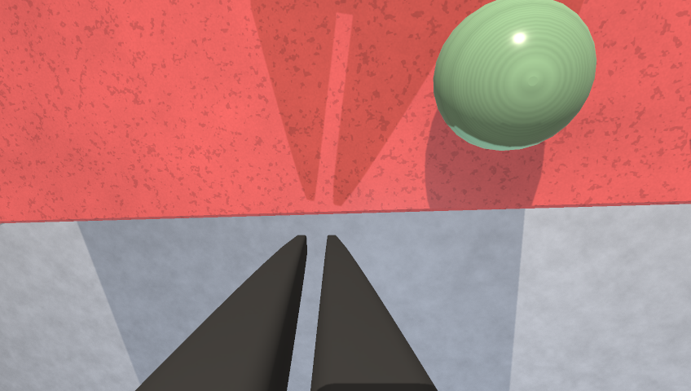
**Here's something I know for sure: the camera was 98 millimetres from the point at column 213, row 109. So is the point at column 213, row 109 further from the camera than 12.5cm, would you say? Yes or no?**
No.

